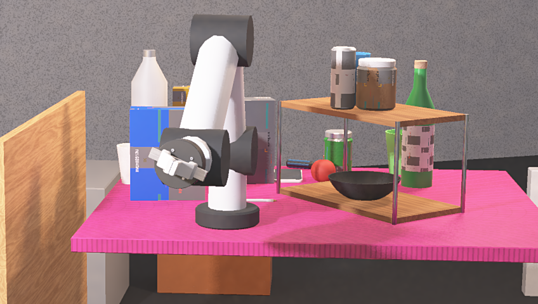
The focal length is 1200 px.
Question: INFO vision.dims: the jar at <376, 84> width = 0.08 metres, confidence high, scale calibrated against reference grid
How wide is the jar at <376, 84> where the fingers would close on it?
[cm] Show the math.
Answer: Real size ~ 8.0 cm (as stated)
So the width is 8.0 cm.
